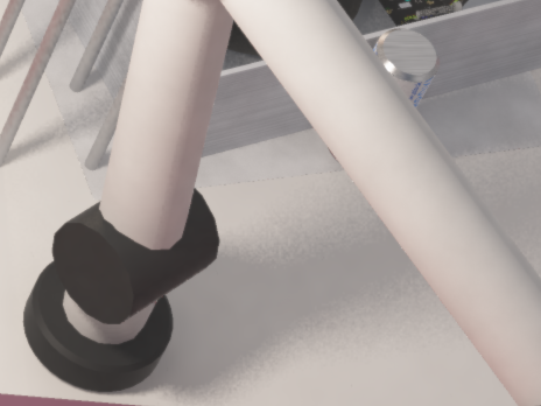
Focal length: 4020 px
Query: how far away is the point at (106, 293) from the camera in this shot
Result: around 2.99 meters
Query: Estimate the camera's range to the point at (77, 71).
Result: around 3.22 meters
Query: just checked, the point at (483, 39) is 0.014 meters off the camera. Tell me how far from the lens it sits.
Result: 0.014 meters can't be right. It looks like about 3.31 meters.
